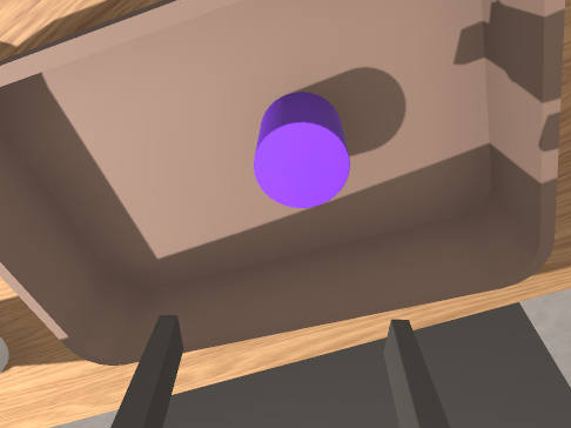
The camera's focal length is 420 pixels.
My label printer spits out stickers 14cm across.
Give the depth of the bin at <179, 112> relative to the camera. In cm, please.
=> 23.5cm.
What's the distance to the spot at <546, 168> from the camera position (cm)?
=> 18.1cm.
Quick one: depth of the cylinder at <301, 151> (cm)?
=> 19.8cm.
